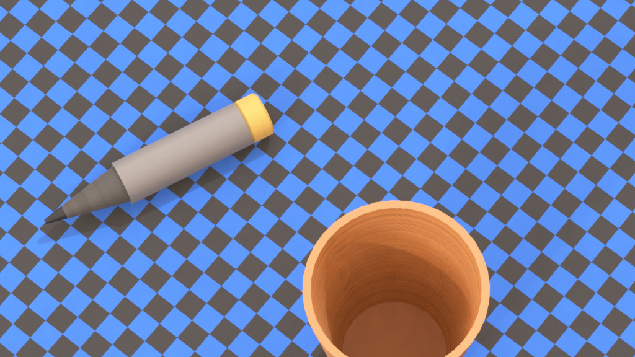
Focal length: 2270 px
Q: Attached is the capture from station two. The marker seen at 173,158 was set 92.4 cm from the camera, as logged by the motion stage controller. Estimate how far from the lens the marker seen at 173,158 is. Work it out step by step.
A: Depth = 92.4 cm (from the question)
So the depth is 92.4 cm.
